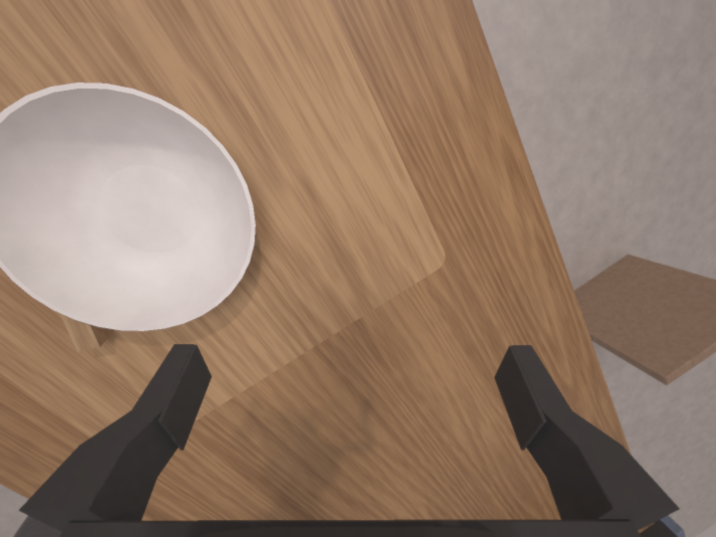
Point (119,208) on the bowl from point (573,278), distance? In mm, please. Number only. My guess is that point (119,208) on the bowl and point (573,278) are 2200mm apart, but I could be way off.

1836

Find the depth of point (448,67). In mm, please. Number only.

287

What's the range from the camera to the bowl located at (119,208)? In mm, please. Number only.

262

